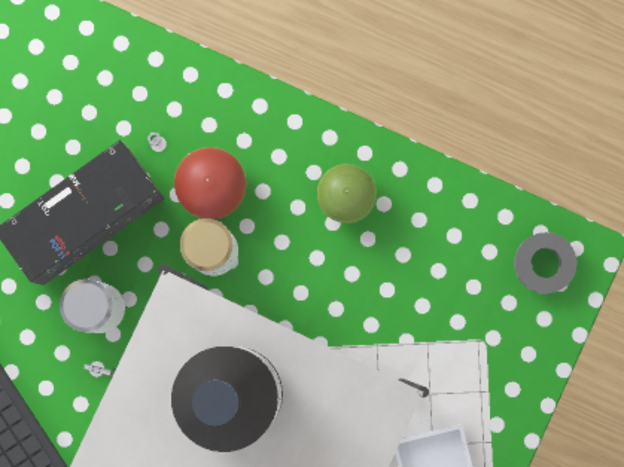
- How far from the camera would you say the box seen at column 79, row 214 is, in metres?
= 2.08
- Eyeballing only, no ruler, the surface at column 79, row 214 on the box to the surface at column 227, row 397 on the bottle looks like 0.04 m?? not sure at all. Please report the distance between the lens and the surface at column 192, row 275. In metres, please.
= 2.18
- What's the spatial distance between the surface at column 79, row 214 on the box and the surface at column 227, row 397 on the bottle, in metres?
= 0.77
